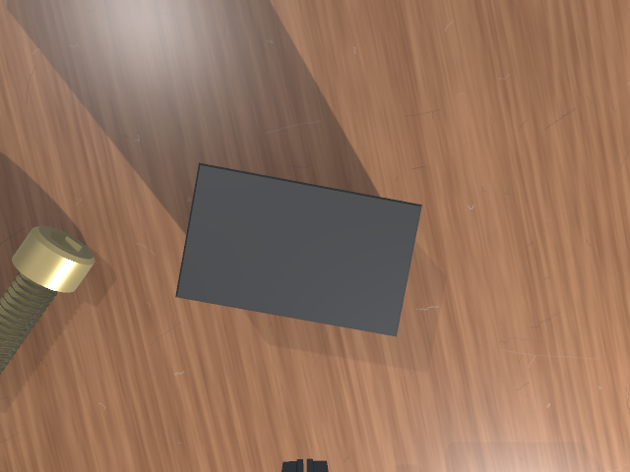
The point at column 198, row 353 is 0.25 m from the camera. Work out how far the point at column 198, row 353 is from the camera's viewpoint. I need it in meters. 0.25
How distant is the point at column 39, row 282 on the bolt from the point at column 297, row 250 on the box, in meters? 0.12
